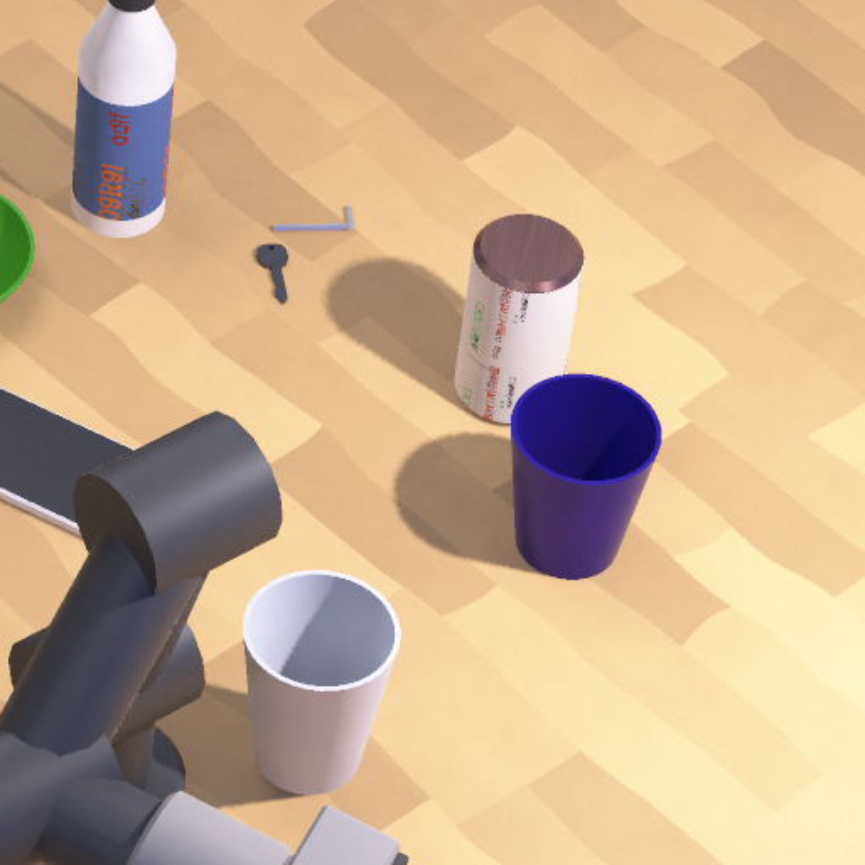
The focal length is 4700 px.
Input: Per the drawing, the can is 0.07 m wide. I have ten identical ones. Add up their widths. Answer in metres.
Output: 0.7 m
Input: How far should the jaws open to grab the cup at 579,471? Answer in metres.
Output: Approx. 0.08 m
